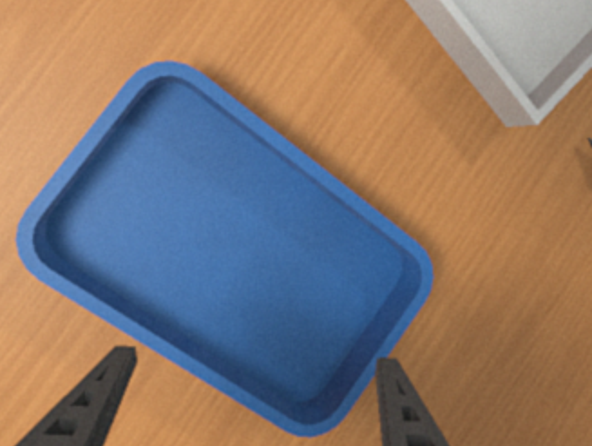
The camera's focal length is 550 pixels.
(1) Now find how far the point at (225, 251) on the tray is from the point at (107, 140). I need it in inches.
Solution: 2.5
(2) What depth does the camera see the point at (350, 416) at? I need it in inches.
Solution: 10.2
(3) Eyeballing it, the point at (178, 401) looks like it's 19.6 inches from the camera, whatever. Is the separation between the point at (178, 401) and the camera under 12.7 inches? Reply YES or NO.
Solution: YES
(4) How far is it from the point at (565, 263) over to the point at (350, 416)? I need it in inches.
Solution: 5.2
